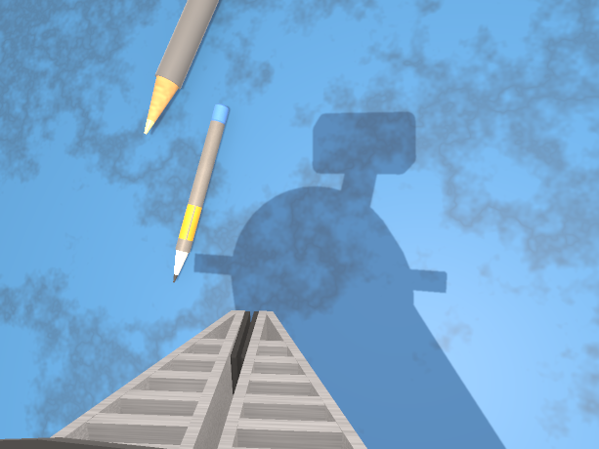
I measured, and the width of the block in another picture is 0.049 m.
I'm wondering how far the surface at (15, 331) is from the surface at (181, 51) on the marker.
My estimate is 0.218 m.
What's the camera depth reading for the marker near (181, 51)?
I'd estimate 0.24 m.
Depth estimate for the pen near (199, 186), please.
About 0.233 m from the camera.
